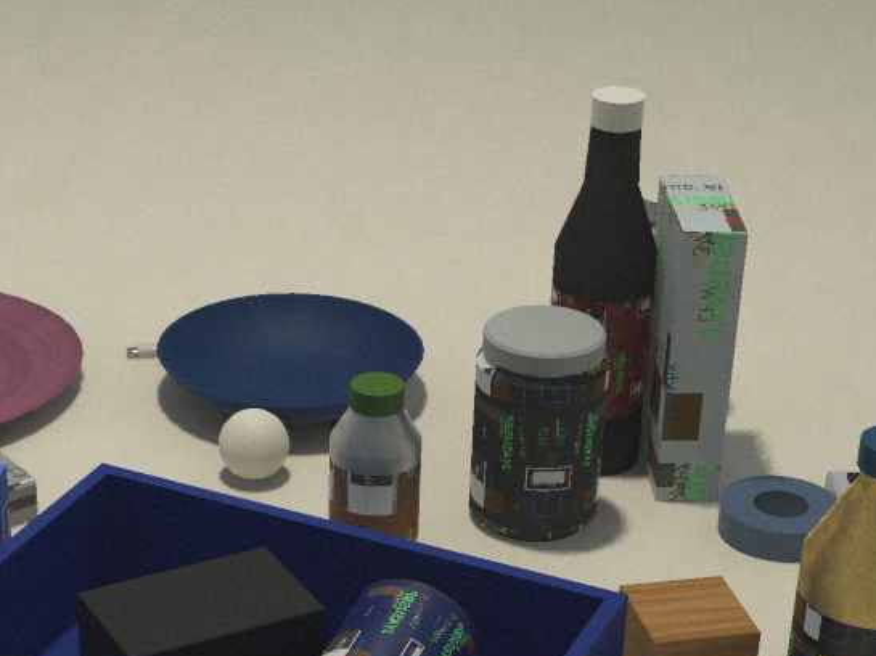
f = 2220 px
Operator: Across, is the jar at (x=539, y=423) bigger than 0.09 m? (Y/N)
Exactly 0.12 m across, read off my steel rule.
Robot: Y
